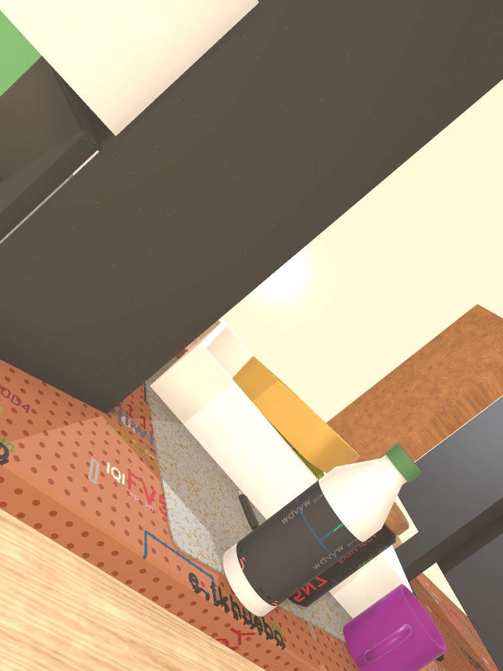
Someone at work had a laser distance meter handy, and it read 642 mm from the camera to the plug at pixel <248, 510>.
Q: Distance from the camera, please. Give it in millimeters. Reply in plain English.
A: The camera is separated from the plug at pixel <248, 510> by 642 mm.
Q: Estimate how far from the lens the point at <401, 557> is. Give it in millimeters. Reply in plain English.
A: Seen from the camera, the point at <401, 557> lies at a depth of 1041 mm.
